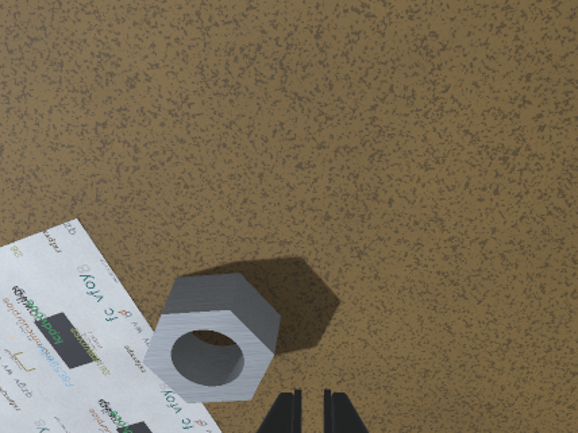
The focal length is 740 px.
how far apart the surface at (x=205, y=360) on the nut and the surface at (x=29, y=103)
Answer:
10.4 centimetres
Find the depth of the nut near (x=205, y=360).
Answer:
26.1 centimetres
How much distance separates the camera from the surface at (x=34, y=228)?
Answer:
24.9 centimetres
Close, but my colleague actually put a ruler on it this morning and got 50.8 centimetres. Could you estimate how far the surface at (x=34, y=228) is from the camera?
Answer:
50.8 centimetres
